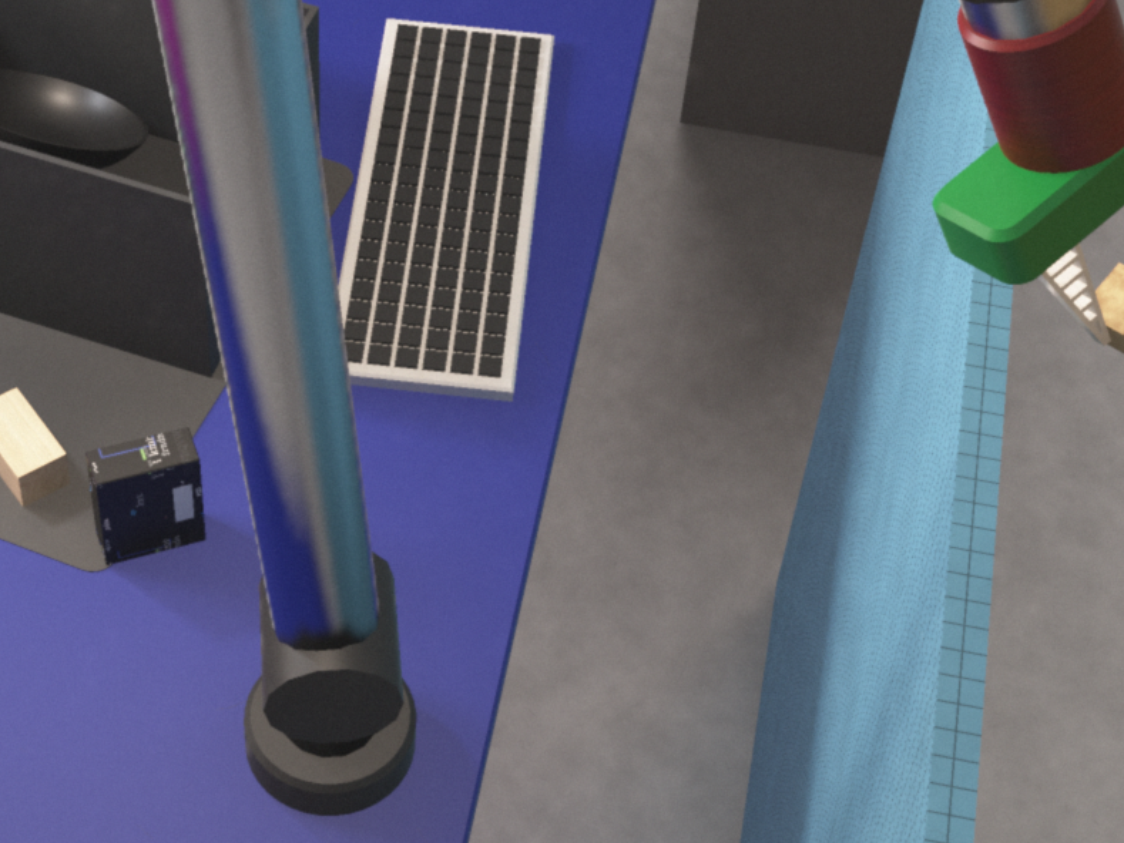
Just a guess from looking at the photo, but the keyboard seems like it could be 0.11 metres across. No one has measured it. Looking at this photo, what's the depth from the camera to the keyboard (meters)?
1.71 m
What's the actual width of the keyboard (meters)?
0.13 m
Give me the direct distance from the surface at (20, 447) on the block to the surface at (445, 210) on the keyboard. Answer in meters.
0.36 m
